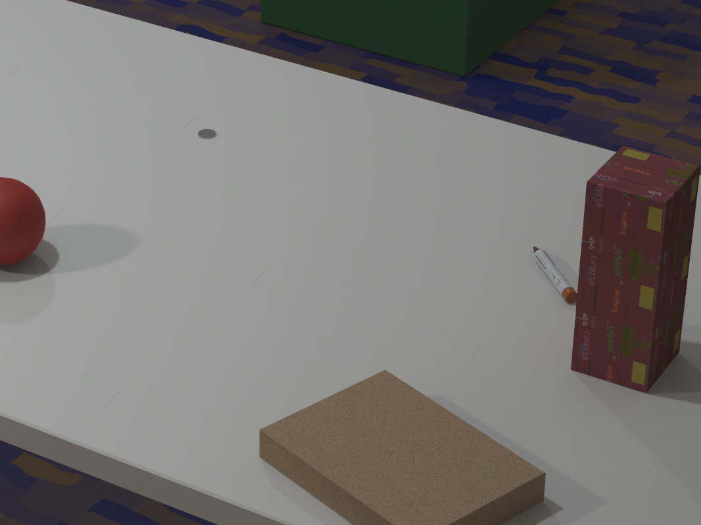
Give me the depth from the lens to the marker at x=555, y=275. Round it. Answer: 200cm
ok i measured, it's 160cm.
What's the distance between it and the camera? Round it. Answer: 160cm
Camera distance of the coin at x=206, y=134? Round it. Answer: 180cm
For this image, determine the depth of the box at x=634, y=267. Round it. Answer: 144cm
